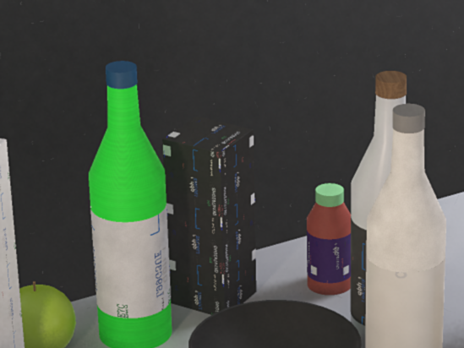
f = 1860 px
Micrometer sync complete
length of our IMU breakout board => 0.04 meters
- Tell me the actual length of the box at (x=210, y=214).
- It measures roughly 0.21 meters.
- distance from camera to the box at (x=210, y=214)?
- About 1.93 meters from the camera.
